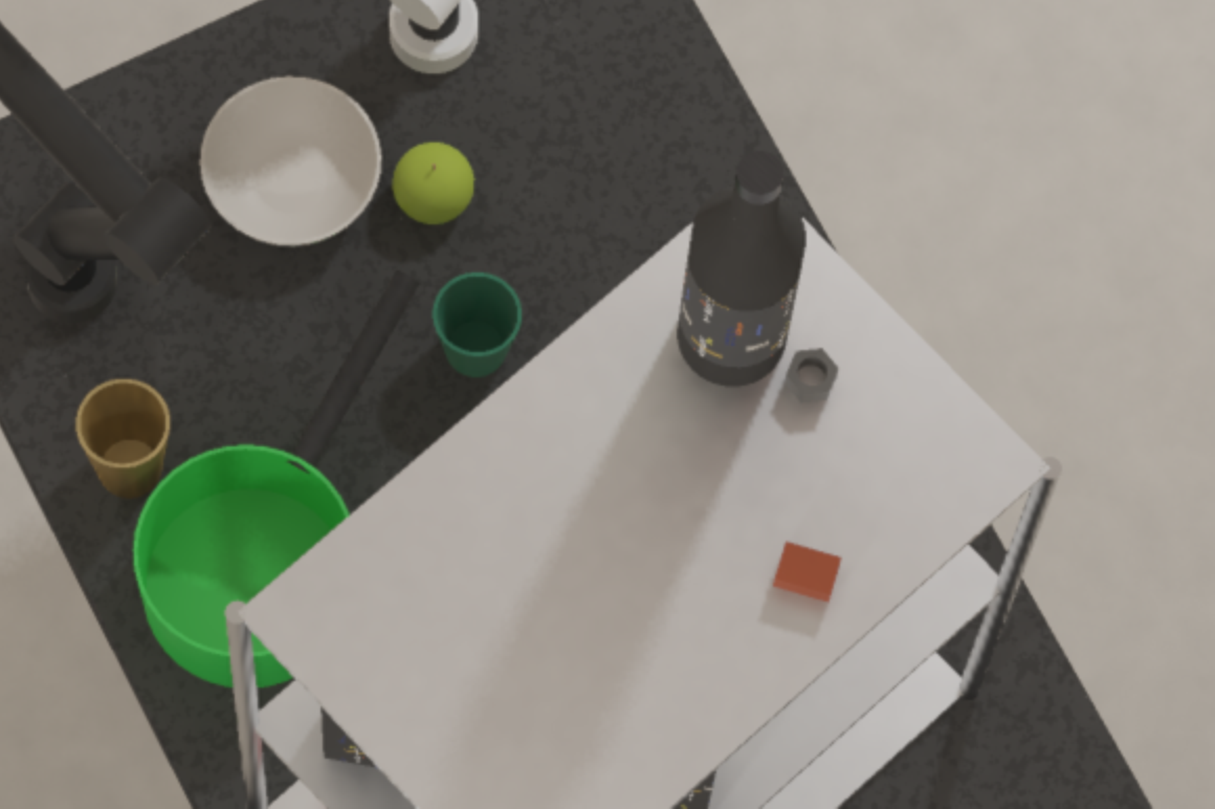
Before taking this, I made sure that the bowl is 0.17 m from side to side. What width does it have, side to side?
0.17 m

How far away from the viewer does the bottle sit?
4.03 m

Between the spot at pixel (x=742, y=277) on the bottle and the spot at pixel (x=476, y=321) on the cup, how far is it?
0.95 m

